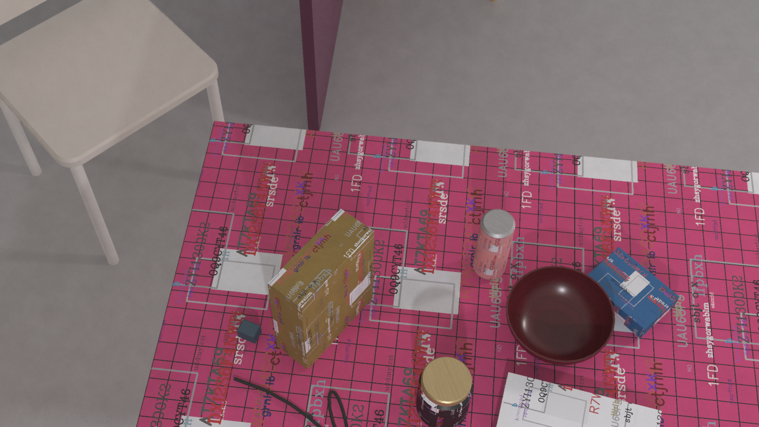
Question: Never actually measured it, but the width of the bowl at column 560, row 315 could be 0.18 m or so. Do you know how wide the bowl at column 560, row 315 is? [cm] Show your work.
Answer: Depth ≈ 154.1 cm
Edges: (521, 276), (597, 353)
Size in pixels = √((597 - 521)² + (353 - 276)²) = 108 px
Focal length ≈ 1000 px
Physical size = depth × size in pixels / focal length = 154.1 × 108 / 1000 = 16.6 cm
